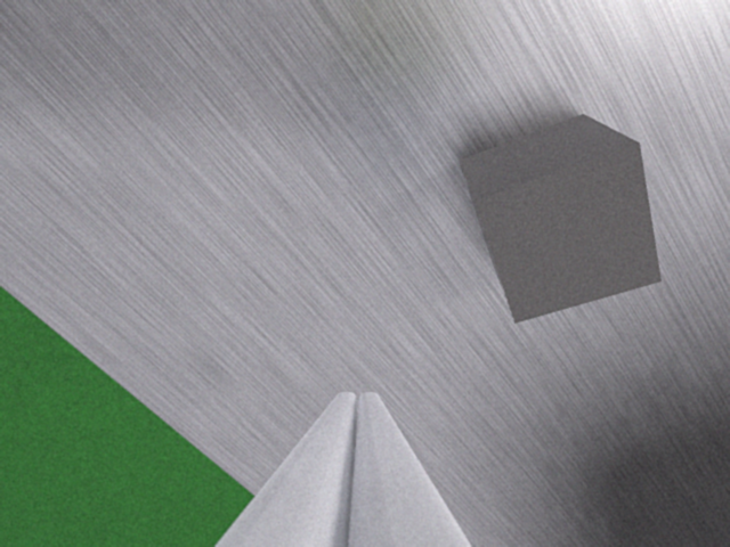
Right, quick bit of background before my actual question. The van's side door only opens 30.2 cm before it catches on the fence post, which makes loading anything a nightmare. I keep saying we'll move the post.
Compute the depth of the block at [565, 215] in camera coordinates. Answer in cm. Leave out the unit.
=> 13.1
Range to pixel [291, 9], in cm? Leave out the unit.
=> 15
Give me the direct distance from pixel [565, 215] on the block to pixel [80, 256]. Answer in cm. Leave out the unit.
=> 18.4
